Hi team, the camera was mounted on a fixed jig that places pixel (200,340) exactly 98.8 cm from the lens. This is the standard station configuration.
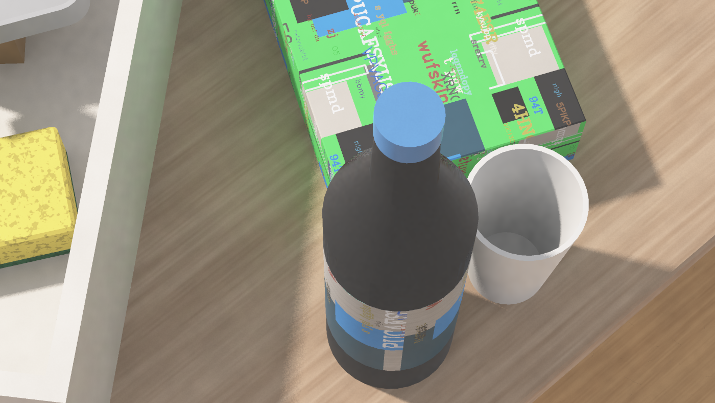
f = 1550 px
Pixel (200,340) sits 98.8 cm from the camera.
